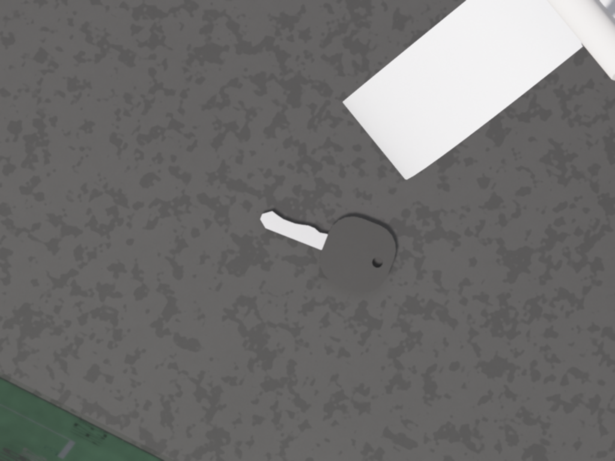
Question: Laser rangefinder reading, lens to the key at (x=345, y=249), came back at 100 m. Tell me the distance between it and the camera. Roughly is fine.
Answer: Roughly 100 cm. The 100 m figure must have the wrong number or unit.

